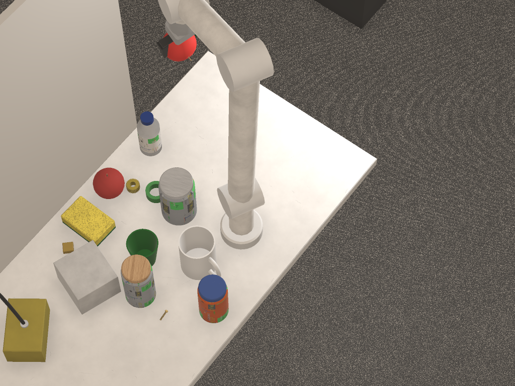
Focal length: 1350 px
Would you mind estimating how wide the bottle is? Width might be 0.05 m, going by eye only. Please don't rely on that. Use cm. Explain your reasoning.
Distance: about 309.5 cm
Opposite edges: (137, 135), (160, 132)
Size in pixels = sqrt((160 - 137)^2 + (135 - 132)^2) = 23 px
Actual size = distance * size in pixels / focal length = 309.5 * 23 / 1350 = 5.3 cm
